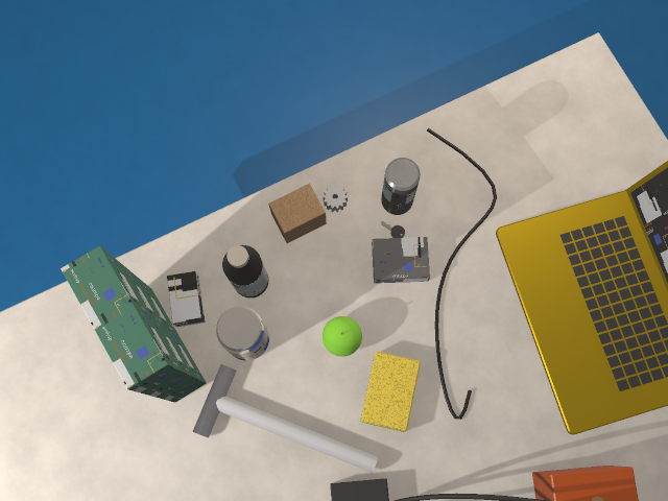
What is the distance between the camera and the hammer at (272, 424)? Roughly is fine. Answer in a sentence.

The scene depth at the hammer at (272, 424) is 119 cm.

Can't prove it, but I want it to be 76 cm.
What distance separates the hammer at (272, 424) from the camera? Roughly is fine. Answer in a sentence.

The distance between the lens and the hammer at (272, 424) is 119 cm.

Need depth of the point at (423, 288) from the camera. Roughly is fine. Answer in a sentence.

The range from the camera to the point at (423, 288) is 127 cm.

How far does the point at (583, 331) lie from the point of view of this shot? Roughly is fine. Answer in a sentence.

The distance from the camera to the point at (583, 331) is 124 cm.

